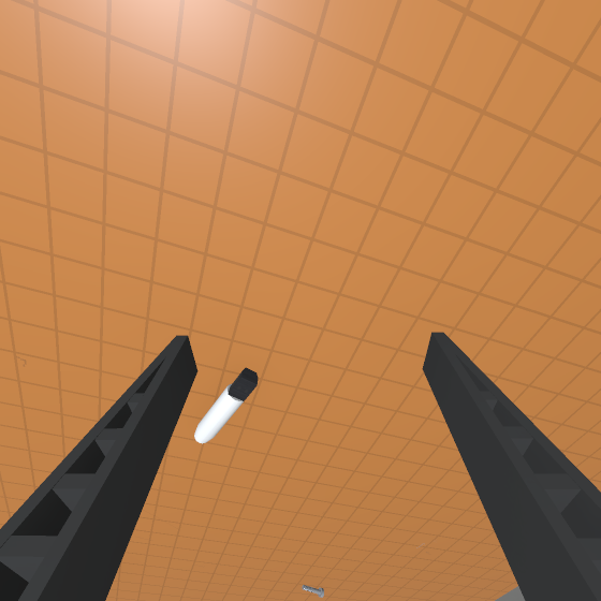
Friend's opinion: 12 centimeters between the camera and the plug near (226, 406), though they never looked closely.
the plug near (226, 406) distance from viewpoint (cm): 13.3
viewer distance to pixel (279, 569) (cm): 23.4
